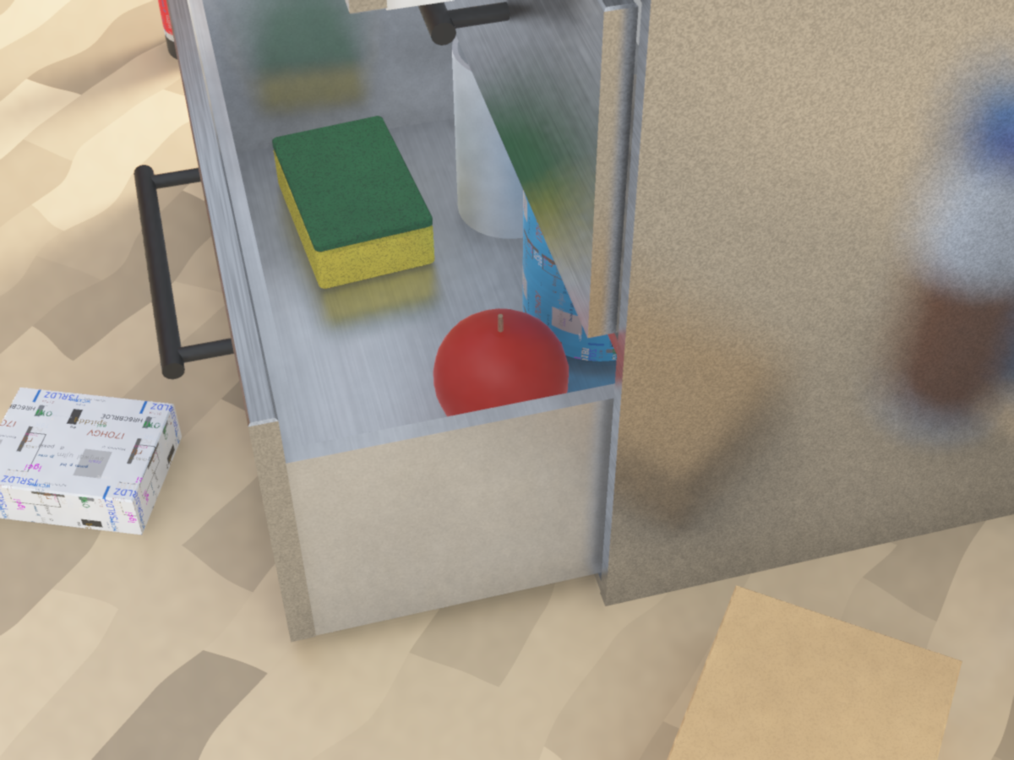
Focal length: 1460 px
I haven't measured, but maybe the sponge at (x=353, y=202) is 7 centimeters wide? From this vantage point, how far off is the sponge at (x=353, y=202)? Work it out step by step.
Physical span ≈ 7.6 cm
Edge pixels: (291, 215), (416, 185)
Span in the image = √((416 - 291)² + (215 - 185)²) = 129 px
Distance from the camera = focal length × physical span / span in the image = 1460 × 7.6 / 129 = 86.0 cm
